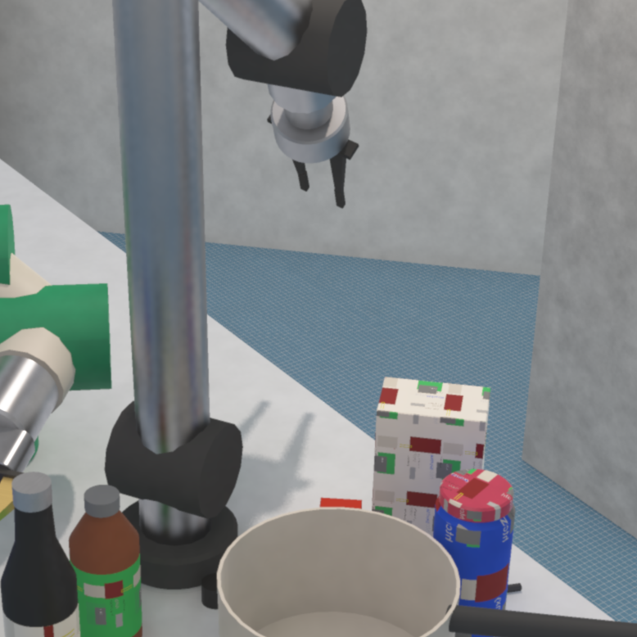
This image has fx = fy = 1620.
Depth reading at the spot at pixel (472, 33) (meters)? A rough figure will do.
3.5m

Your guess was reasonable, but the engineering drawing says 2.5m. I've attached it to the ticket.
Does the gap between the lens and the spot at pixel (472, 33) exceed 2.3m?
Yes

